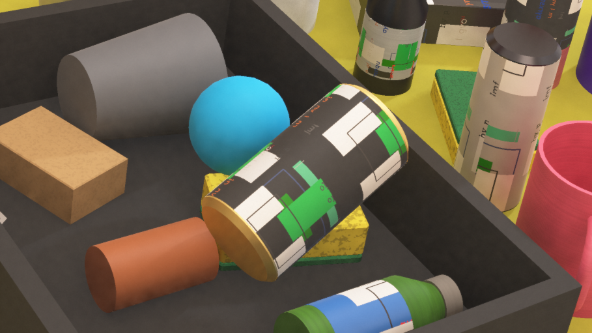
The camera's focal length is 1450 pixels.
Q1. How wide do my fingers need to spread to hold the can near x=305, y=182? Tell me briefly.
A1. Maybe 6.4 centimeters.

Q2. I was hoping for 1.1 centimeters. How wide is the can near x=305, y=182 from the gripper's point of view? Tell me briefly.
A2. About 6.4 centimeters across.

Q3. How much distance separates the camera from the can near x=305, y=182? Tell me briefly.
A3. Somewhere near 86.3 centimeters.

